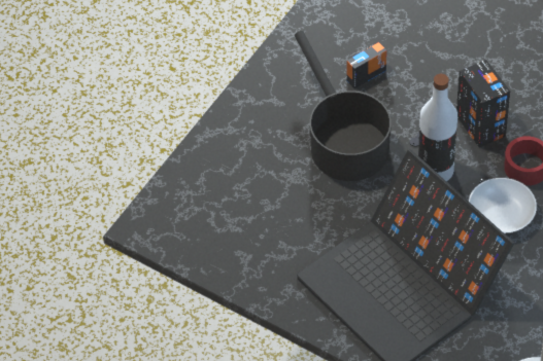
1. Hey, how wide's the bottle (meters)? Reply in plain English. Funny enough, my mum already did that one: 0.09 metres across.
In reality, the bottle is 0.09 metres wide.
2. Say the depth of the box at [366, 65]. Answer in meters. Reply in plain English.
Measured from the camera, the box at [366, 65] is 6.29 metres away.
